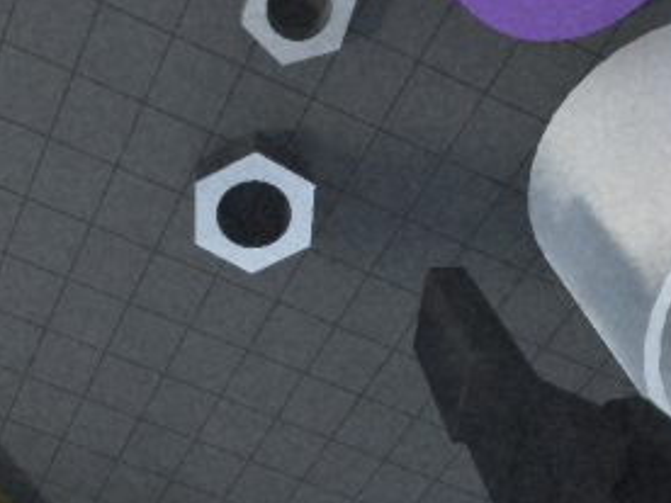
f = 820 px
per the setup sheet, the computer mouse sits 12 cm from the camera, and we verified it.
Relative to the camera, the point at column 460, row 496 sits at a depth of 30.6 cm.
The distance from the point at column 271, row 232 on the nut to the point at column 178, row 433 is 8.9 cm.
